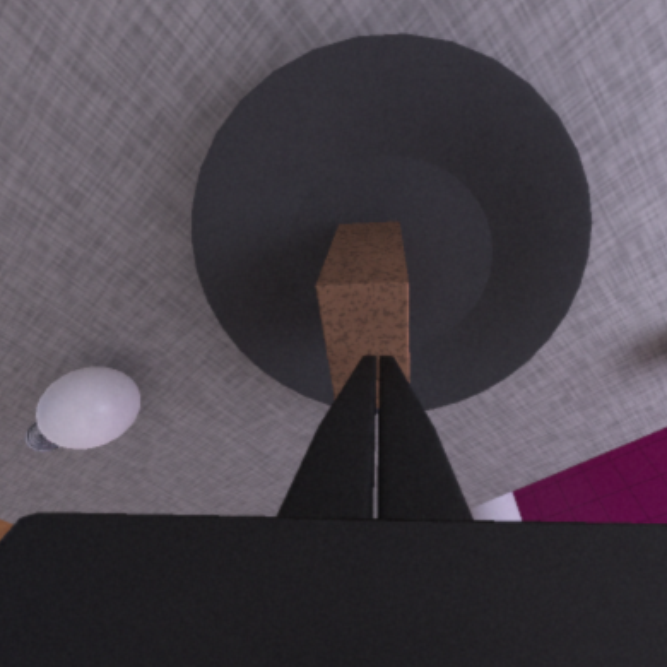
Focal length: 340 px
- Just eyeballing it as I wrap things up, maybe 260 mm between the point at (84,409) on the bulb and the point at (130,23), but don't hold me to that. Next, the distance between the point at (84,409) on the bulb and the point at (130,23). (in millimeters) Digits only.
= 221
